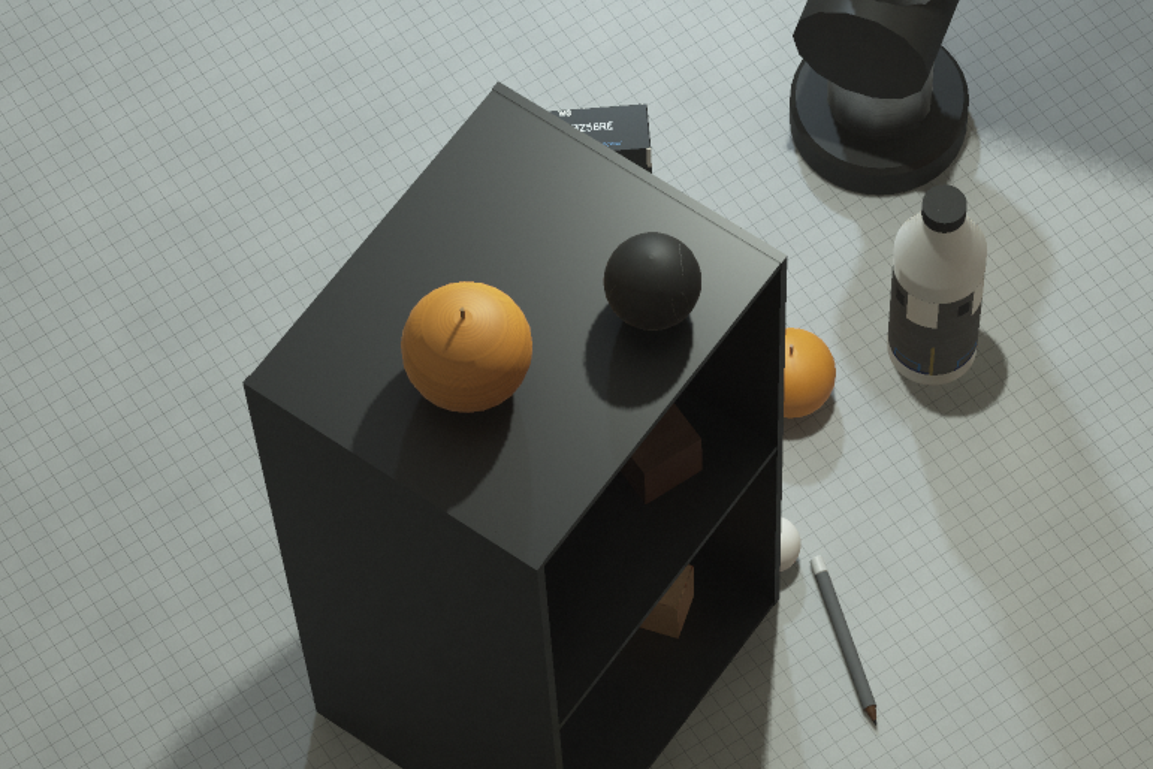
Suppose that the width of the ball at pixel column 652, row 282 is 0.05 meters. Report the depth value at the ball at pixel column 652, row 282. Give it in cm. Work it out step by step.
Real span = 5.0 cm (your figure)
Edges: (604, 281), (700, 281)
Apparent span = 700 - 604 = 96 px
Focal length ≈ 4170 px
Depth = focal length × real span / apparent span = 4170 × 5.0 / 96 = 217.2 cm
